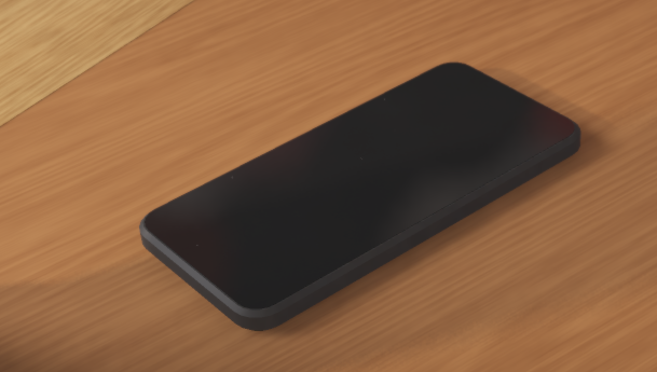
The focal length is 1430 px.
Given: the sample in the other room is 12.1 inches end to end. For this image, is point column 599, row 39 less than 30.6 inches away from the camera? yep
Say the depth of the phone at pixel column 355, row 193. ~18 inches
